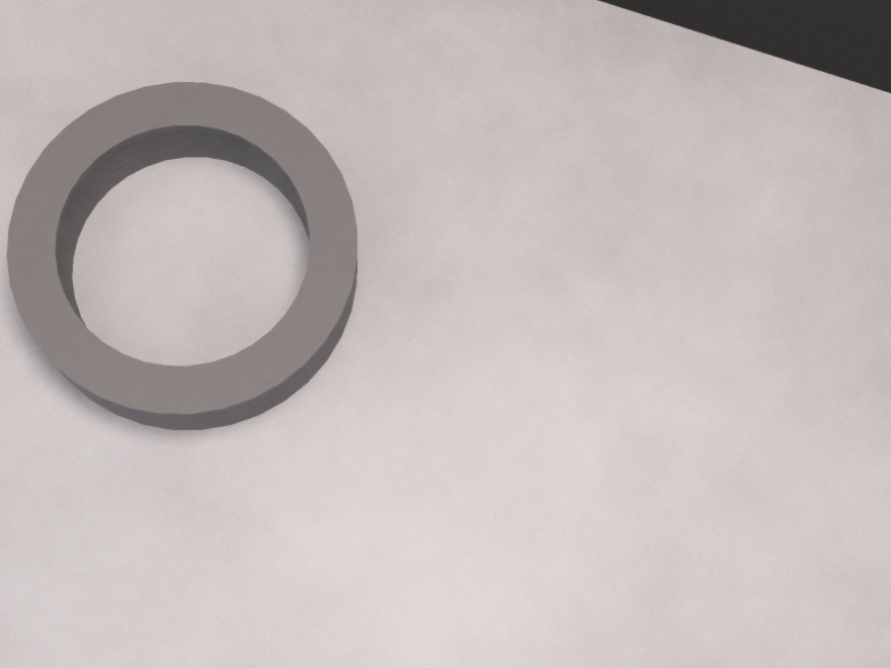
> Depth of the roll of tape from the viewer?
392 mm
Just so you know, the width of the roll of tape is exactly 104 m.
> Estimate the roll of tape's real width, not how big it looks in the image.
That 104 m doesn't fit this picture. I'd estimate 104 mm.
